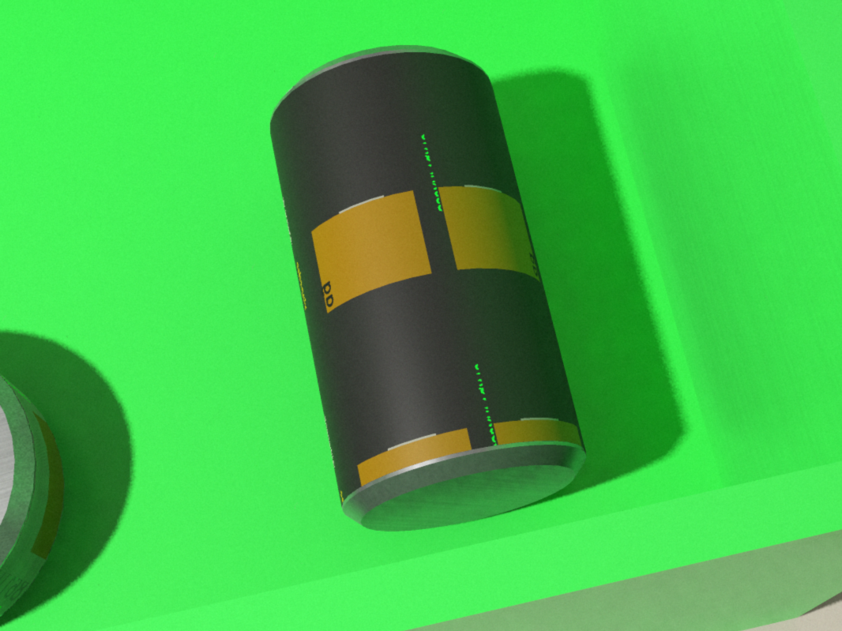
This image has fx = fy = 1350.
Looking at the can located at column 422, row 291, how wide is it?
6.4 cm

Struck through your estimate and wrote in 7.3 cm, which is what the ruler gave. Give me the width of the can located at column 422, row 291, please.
7.3 cm

